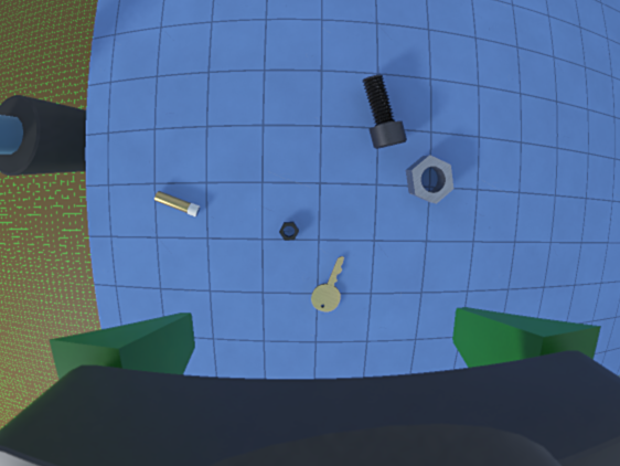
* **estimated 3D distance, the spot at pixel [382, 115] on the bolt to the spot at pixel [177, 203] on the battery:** 200 mm
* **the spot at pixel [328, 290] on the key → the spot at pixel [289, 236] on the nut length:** 64 mm
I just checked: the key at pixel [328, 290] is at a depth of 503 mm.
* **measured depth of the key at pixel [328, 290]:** 503 mm
